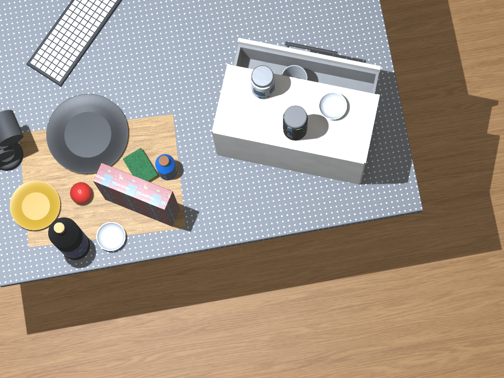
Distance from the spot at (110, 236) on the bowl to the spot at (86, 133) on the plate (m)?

0.33 m

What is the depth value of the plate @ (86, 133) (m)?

4.28 m

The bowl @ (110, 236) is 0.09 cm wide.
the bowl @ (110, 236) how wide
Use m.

It looks closer to 0.09 m, so I'd double-check that 0.09 cm.

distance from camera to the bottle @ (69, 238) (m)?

3.96 m

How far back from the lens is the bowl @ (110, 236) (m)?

4.21 m

